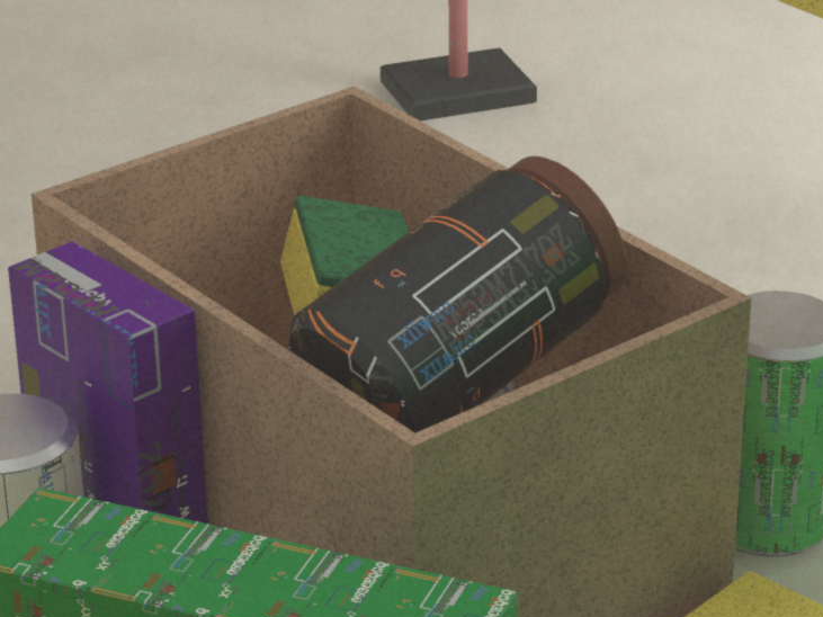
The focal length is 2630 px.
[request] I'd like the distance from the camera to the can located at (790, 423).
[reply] About 128.7 cm from the camera.
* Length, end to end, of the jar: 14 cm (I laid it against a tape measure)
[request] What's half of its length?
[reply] Going by the figure you gave, it's 7 cm.
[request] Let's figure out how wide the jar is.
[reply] 7.7 cm
